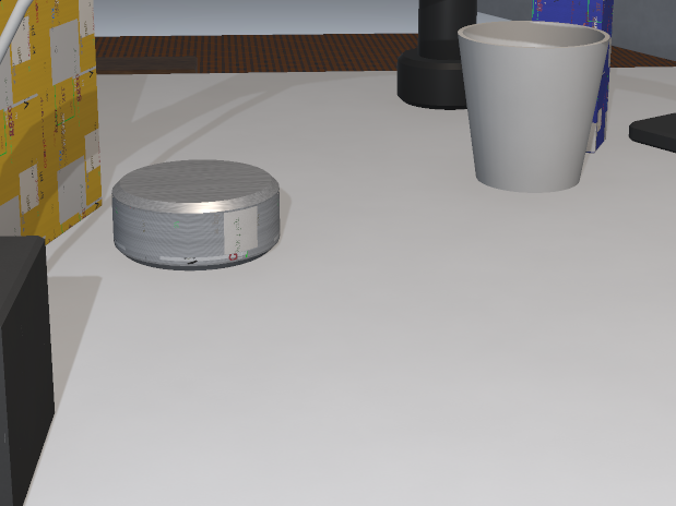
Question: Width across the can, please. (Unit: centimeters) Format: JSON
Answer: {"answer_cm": 8.2}

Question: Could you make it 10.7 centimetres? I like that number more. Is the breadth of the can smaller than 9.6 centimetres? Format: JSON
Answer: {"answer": true}

